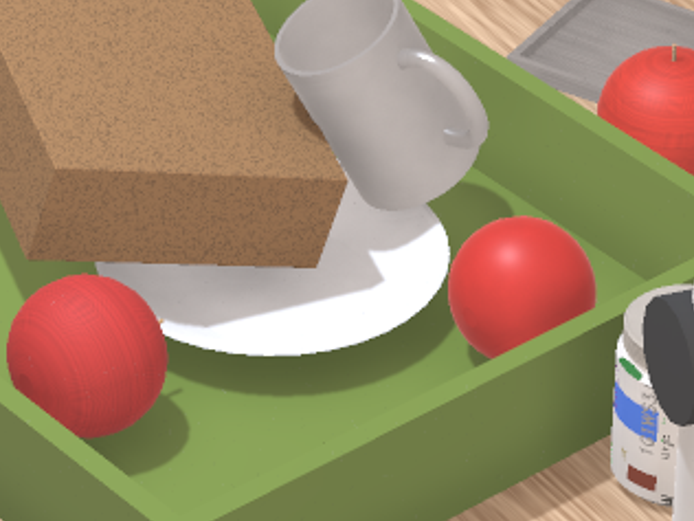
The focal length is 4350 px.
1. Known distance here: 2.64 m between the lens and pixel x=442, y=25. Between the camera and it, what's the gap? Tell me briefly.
Measured from the camera, pixel x=442, y=25 is 2.64 m away.
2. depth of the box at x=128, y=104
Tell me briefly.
The camera is separated from the box at x=128, y=104 by 2.5 m.
